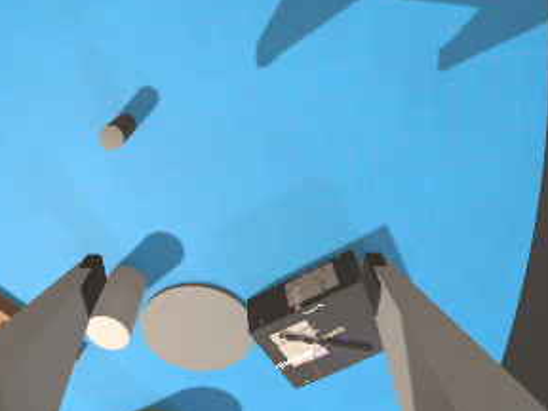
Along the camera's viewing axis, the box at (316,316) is 27.9 cm out.
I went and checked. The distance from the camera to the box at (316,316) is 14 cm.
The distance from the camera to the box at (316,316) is 14 cm.
